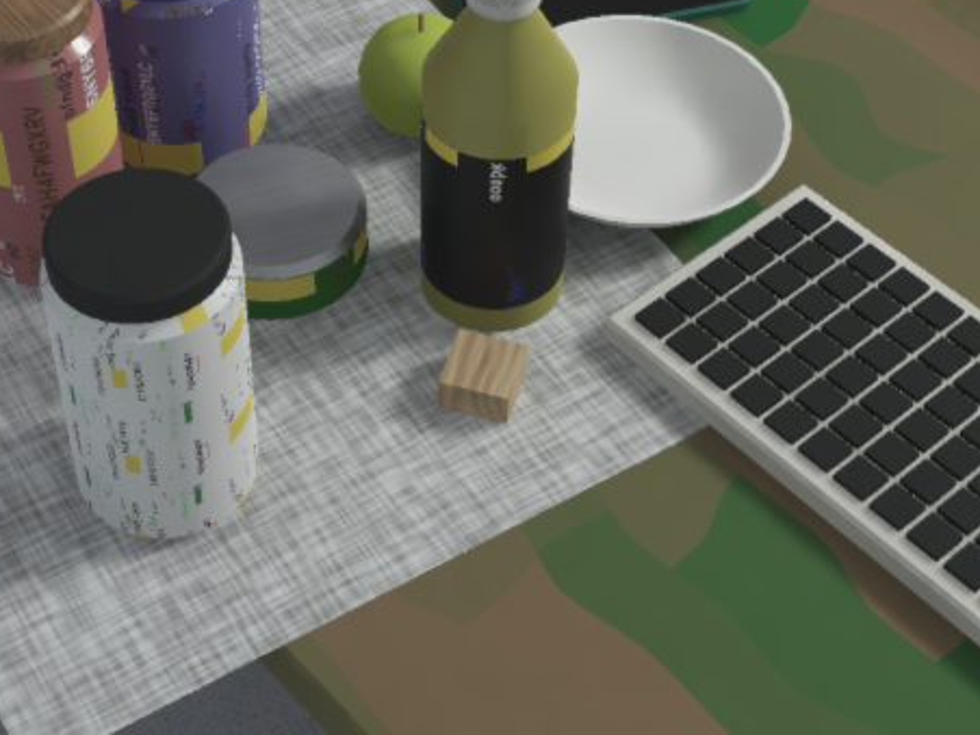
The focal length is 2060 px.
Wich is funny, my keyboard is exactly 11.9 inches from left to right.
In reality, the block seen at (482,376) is 1.3 inches wide.
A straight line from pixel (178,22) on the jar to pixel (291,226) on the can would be 4 inches long.
